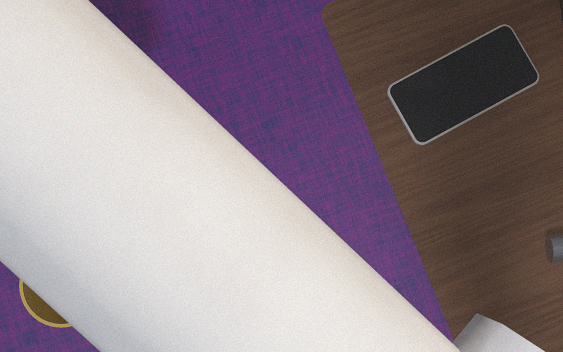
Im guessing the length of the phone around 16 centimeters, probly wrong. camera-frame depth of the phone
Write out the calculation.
Actual size ~ 14.2 cm
Edges: (400, 118), (525, 50)
Size in the image = sqrt((525 - 400)**2 + (118 - 50)**2) = 142 px
Focal length ~ 990 px
Distance from the camera = focal length * actual size / size in the image = 990 * 14.2 / 142 = 99.0 cm
